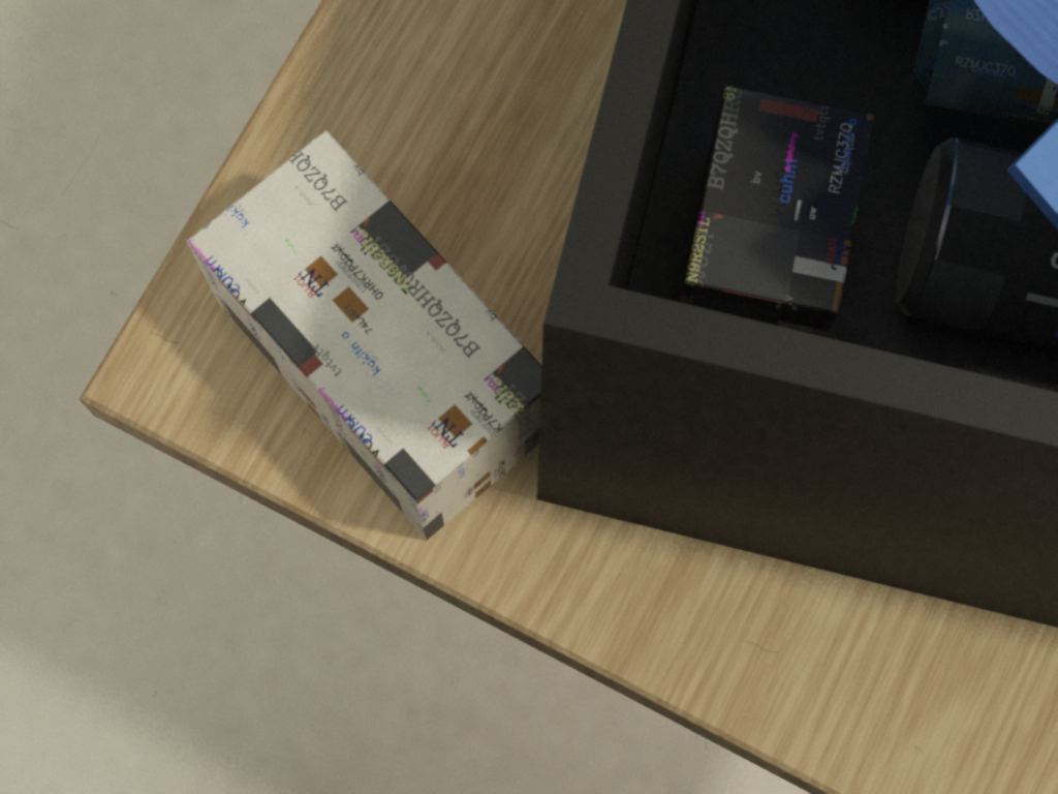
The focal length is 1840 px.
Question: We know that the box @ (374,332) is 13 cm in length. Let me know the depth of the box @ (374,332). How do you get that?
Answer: Real span = 13.0 cm, as given
Endpoints: (252, 188), (502, 473)
Span in pixels = sqrt((502 - 252)**2 + (473 - 188)**2) = 379 px
Distance = focal length * real span / span in pixels = 1840 * 13.0 / 379 = 63.1 cm
